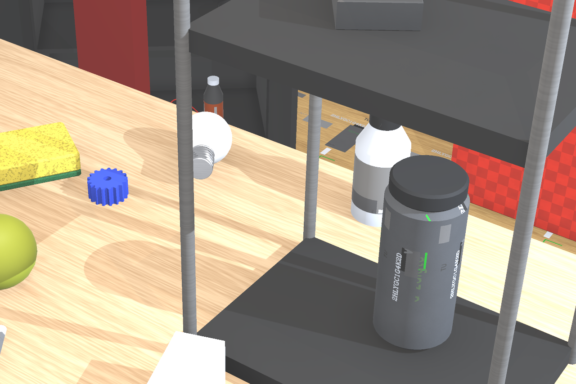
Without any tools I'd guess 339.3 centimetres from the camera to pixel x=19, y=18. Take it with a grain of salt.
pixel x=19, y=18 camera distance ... 264.7 centimetres.
